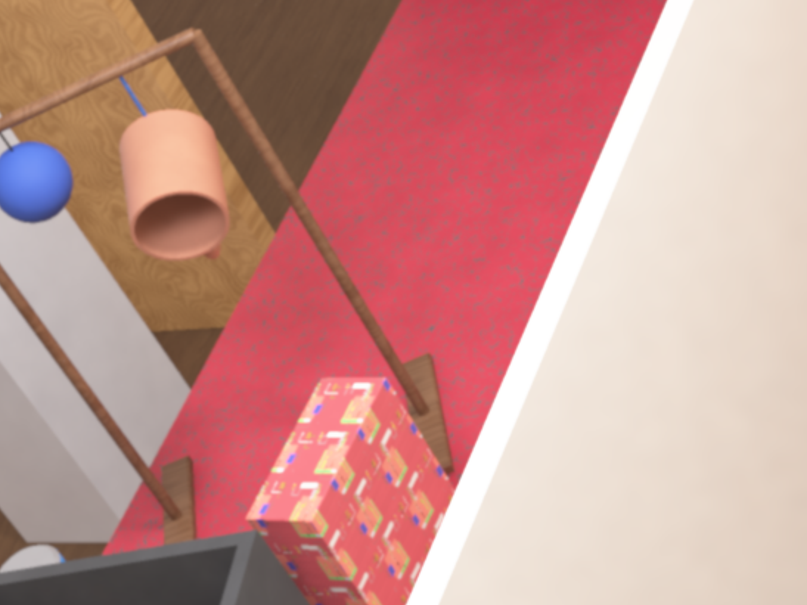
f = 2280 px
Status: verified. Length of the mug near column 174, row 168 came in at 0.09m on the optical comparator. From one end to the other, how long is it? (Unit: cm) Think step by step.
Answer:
True size = 9.0 cm (given)
Answer: 9.0 cm
